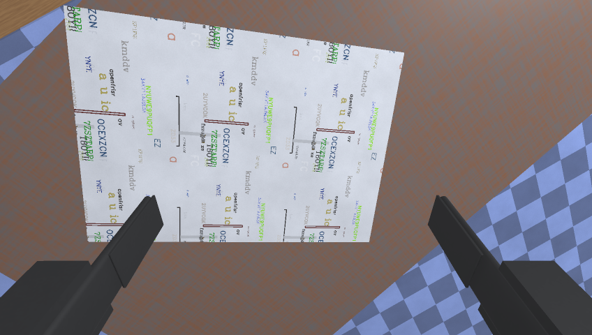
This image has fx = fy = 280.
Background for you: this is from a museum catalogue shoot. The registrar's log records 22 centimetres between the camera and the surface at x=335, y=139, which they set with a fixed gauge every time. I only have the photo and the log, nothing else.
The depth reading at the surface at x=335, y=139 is 22 centimetres.
